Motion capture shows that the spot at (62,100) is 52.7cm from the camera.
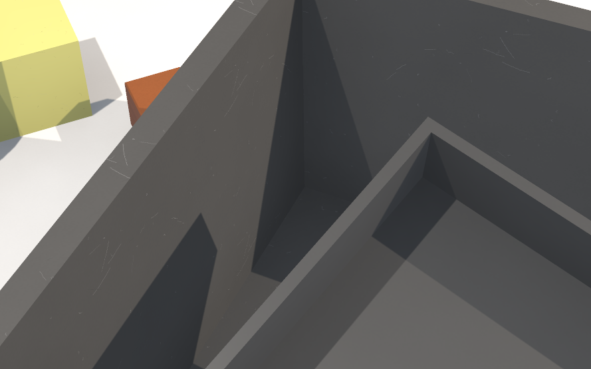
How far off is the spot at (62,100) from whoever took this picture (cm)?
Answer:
52.7
